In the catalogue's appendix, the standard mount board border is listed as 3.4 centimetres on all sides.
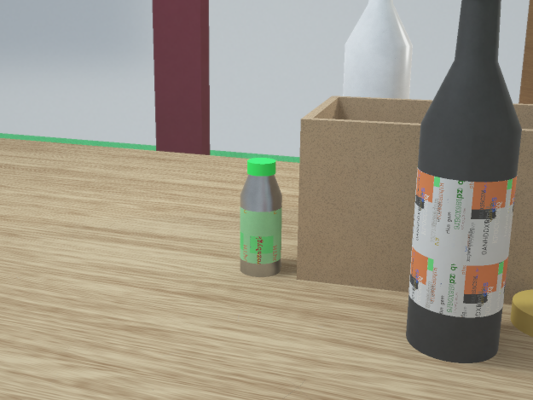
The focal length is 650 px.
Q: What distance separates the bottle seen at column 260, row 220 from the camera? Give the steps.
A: Physical size ~ 12.6 cm
Opposite edges: (260, 158), (260, 276)
Size in the image = 276 - 158 = 118 px
Depth = focal length * physical size / size in the image = 650 * 12.6 / 118 = 69.4 cm
